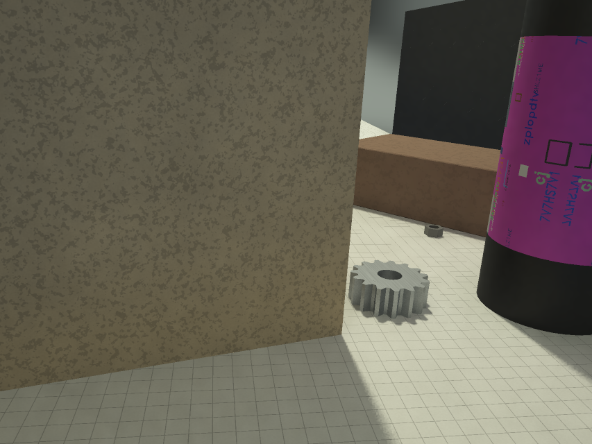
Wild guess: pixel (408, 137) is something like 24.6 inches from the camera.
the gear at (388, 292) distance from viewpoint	11.4 inches.
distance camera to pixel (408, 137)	22.3 inches.
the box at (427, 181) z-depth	17.9 inches.
